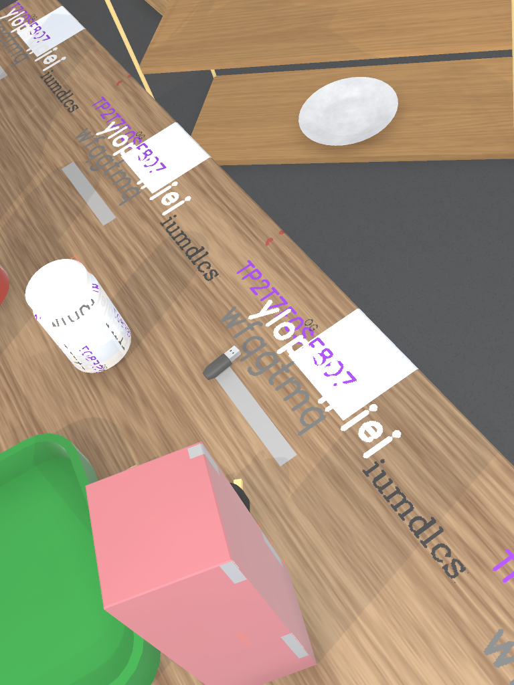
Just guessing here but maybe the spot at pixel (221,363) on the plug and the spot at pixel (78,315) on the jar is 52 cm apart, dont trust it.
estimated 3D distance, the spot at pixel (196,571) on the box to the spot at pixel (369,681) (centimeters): 21
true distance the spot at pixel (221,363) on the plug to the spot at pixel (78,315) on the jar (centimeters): 12.7
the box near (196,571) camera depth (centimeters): 39.9
